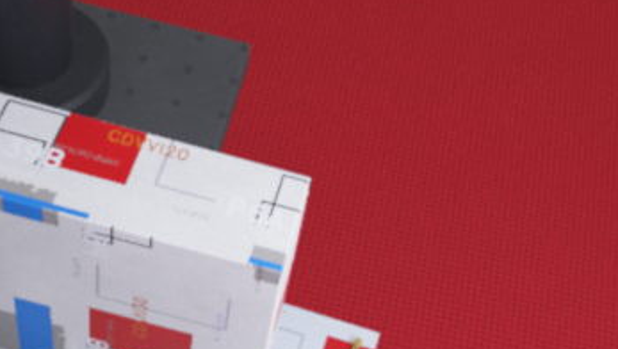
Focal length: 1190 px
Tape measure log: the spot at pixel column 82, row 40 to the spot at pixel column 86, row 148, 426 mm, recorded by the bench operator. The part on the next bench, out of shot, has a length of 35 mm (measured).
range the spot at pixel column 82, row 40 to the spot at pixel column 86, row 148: 426 mm.
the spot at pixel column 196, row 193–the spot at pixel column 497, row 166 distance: 1610 mm.
